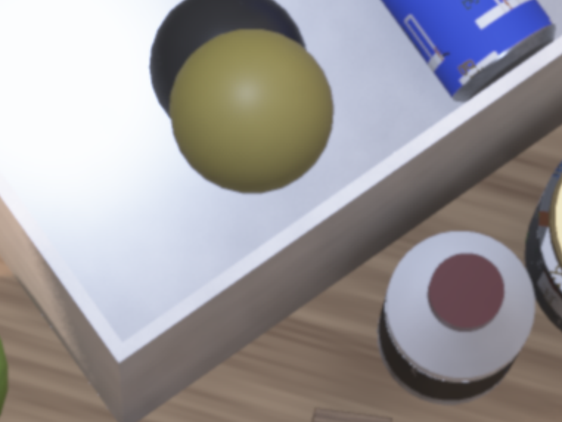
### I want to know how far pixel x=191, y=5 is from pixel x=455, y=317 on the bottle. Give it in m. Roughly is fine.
0.2 meters

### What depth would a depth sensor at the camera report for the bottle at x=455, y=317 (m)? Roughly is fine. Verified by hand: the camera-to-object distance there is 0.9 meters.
0.9 meters

